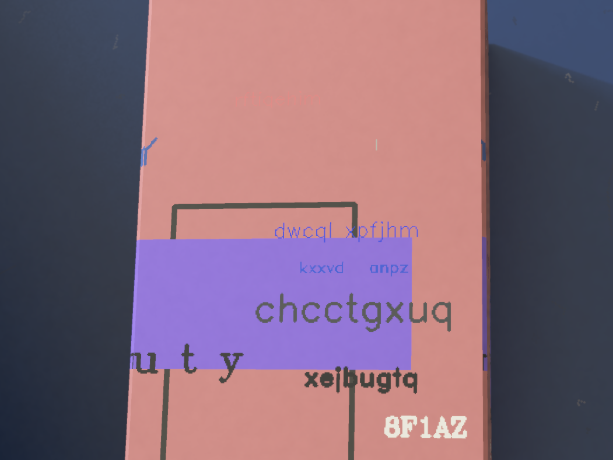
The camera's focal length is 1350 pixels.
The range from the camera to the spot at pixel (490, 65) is 33 cm.
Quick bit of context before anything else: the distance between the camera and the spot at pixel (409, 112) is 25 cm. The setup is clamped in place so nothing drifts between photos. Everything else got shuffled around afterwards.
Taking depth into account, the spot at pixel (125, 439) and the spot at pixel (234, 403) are 9 cm apart.
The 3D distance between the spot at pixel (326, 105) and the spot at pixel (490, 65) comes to 9 cm.
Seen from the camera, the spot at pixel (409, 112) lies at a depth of 25 cm.
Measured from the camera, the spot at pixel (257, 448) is 24 cm away.
